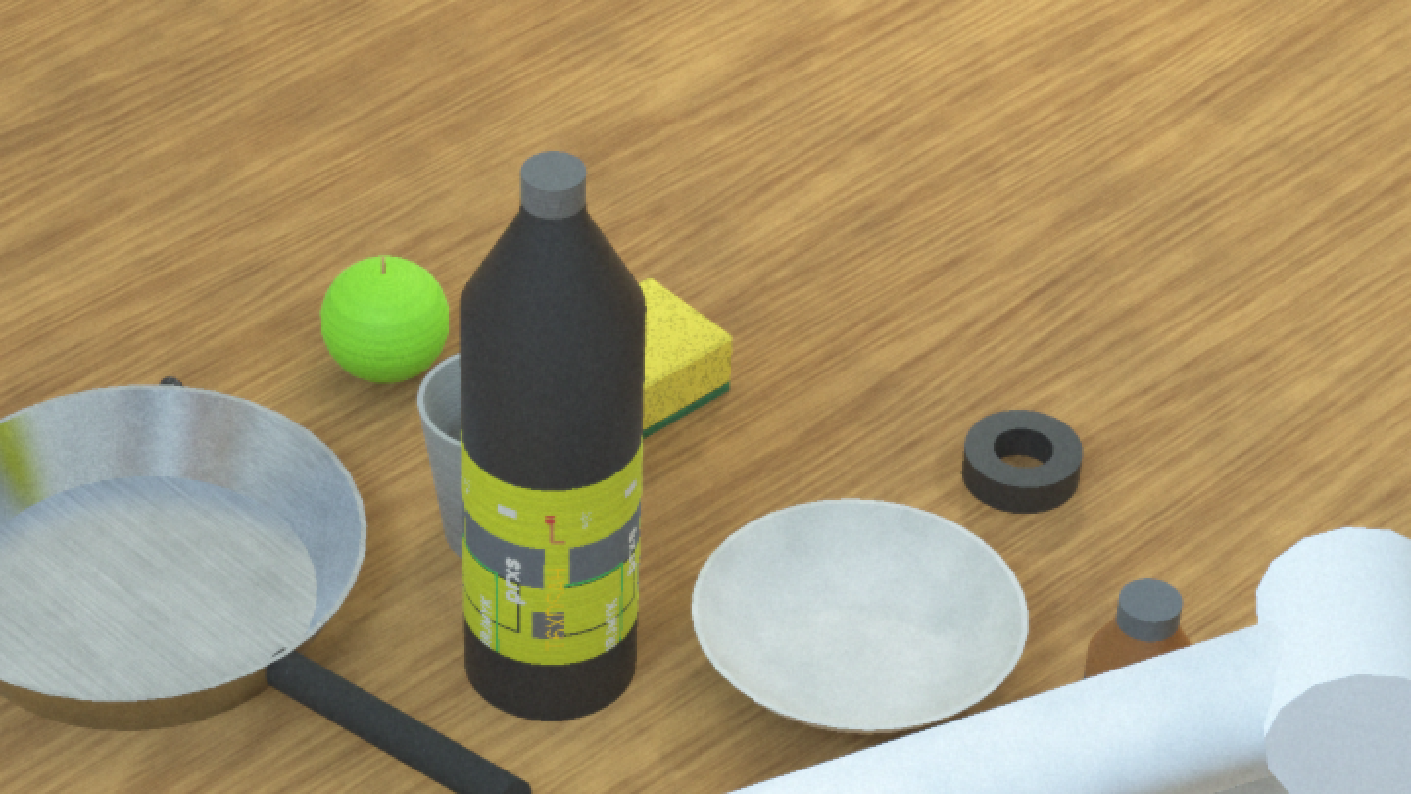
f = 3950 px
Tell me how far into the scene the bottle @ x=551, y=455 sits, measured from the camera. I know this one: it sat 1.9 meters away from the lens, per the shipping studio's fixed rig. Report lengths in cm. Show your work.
Distance from the camera = 190.0 cm (as stated)
There's nothing to calculate: the depth is 190.0 cm.
